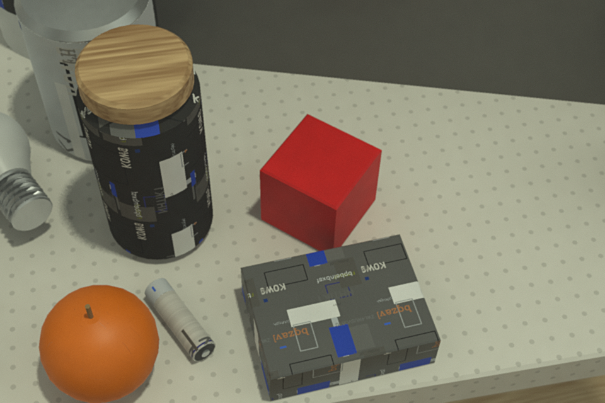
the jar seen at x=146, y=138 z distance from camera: 0.455 m
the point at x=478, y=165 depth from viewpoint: 0.592 m
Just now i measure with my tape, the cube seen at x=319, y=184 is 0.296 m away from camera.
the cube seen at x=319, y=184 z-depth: 0.296 m
